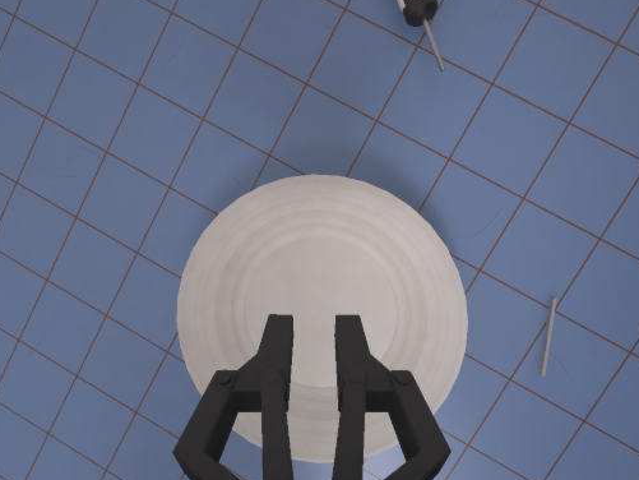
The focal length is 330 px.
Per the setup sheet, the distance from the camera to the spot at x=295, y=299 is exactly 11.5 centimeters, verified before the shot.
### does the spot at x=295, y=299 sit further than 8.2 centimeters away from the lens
Yep.

